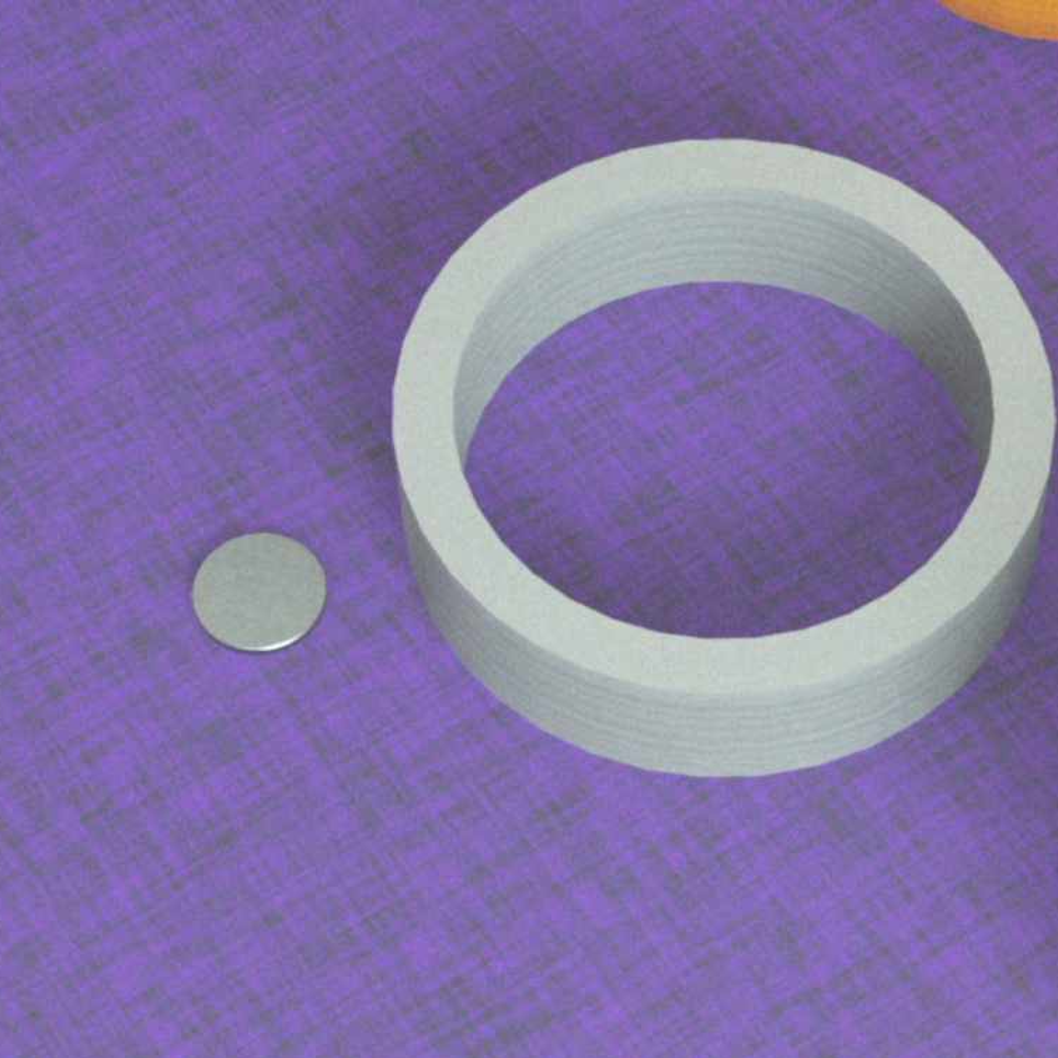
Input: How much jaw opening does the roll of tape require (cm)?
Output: 9.1
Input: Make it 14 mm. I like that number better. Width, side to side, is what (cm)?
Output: 9.1
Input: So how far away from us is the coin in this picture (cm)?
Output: 55.4
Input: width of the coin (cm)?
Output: 1.9
